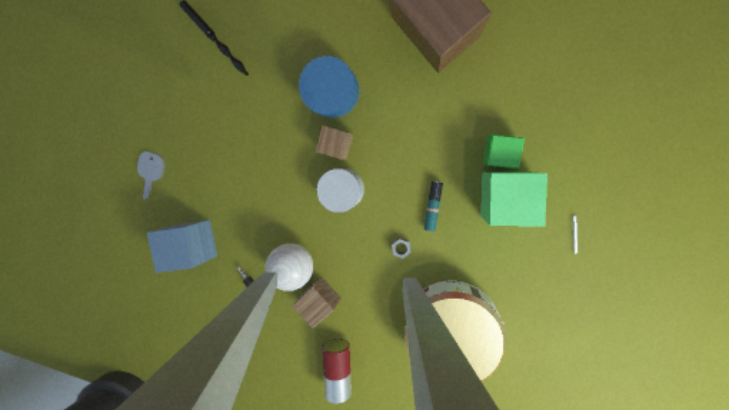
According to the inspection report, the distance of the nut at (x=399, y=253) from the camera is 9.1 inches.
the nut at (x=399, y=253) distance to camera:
9.1 inches
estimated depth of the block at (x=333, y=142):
8.5 inches
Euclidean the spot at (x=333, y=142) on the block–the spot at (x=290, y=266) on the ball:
3.4 inches
